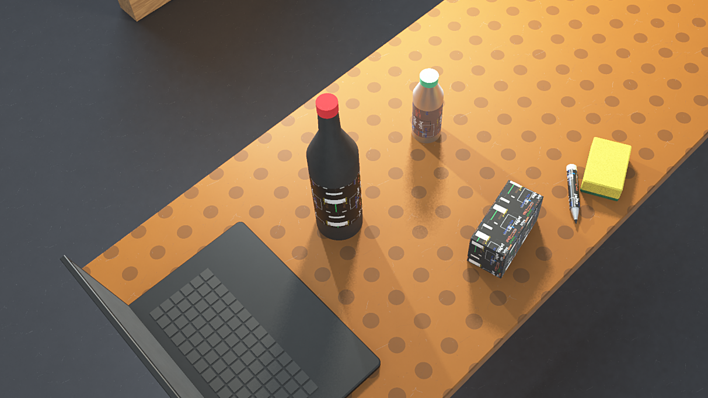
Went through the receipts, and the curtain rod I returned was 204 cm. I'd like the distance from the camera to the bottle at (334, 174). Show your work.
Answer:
Physical size ≈ 7.3 cm
Endpoints: (308, 170), (359, 163)
Size in pixels = sqrt((359 - 308)^2 + (170 - 163)^2) = 51 px
Focal length ≈ 790 px
Distance from the camera = focal length * physical size / size in pixels = 790 * 7.3 / 51 = 113.1 cm
